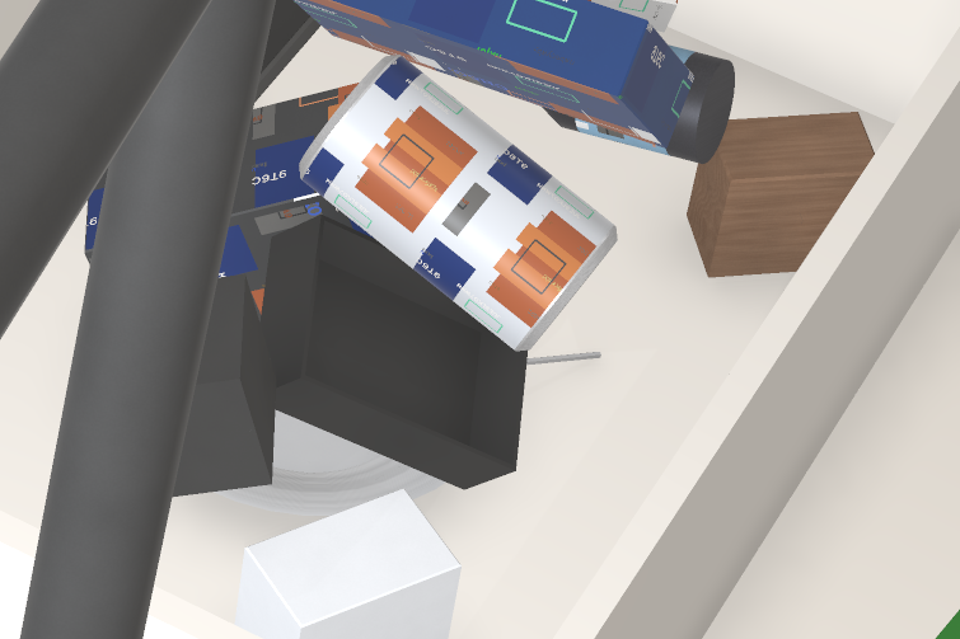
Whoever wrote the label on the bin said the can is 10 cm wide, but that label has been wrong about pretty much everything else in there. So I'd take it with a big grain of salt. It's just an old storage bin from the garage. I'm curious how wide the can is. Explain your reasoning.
Depth ≈ 171.3 cm
Opposite edges: (406, 263), (505, 139)
Size in the image = √((505 − 406)² + (263 − 139)²) = 159 px
Focal length ≈ 4190 px
Real size = depth × size in the image / focal length = 171.3 × 159 / 4190 = 6.5 cm
